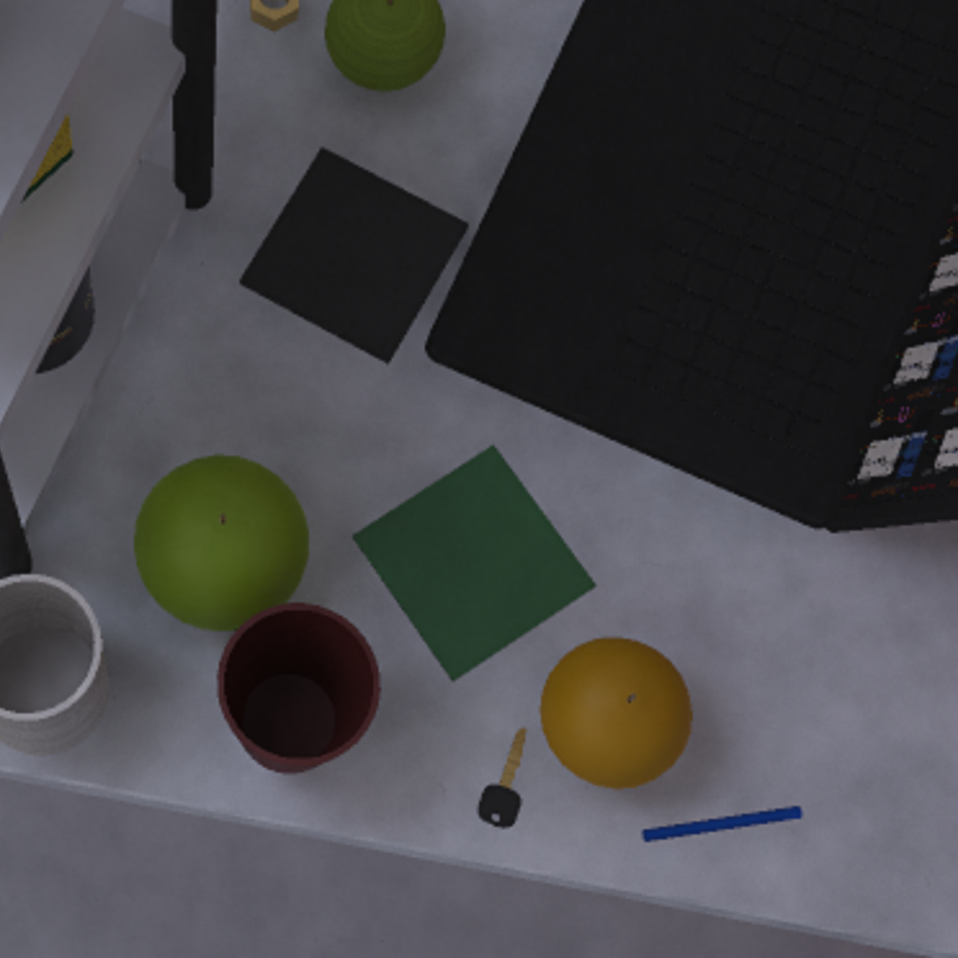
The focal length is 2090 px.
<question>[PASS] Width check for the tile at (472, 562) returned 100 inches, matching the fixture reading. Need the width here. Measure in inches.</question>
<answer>Roughly 3.4 inches. The 100 inches figure must have the wrong number or unit.</answer>
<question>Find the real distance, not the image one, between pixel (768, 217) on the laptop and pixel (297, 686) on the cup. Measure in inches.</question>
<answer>13.7 inches.</answer>
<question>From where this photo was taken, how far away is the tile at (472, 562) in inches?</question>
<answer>40.9 inches.</answer>
